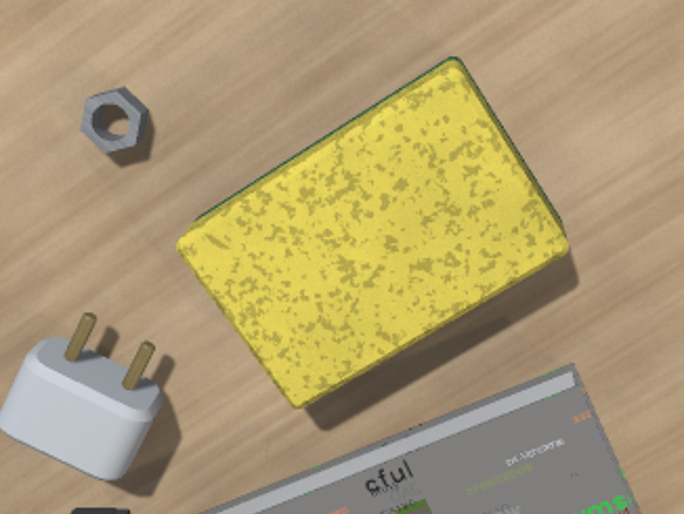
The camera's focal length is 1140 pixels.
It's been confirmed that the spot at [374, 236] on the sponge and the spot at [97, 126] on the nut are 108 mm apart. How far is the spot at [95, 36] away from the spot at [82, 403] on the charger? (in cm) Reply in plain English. Measured in 3D, the distance from the spot at [82, 403] on the charger to the spot at [95, 36] is 13.1 centimeters.
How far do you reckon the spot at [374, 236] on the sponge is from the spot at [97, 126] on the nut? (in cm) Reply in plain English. Measured point to point, the spot at [374, 236] on the sponge and the spot at [97, 126] on the nut are 10.8 centimeters apart.
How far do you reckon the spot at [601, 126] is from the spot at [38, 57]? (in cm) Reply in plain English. The straight-line distance between the spot at [601, 126] and the spot at [38, 57] is 20.1 centimeters.
